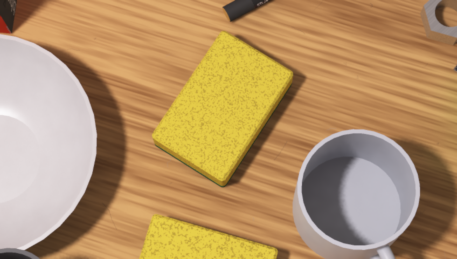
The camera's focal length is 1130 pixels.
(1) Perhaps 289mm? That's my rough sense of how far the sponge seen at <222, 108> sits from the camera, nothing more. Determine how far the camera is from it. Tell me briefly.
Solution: Somewhere near 903mm.
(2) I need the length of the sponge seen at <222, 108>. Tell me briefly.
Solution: Somewhere around 109mm.
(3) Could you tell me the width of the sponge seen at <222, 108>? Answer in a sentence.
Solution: I'd estimate 71mm.
